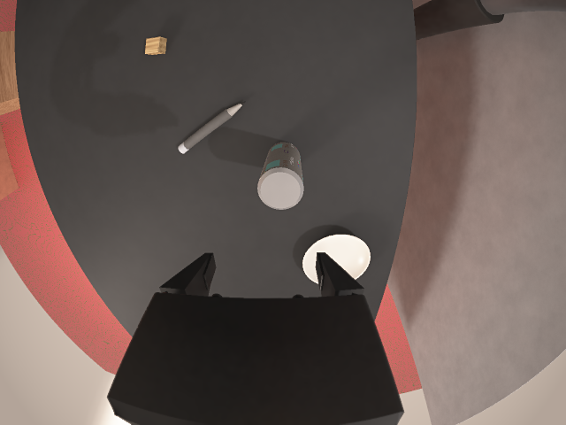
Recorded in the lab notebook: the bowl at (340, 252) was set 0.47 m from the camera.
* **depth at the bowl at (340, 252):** 0.47 m
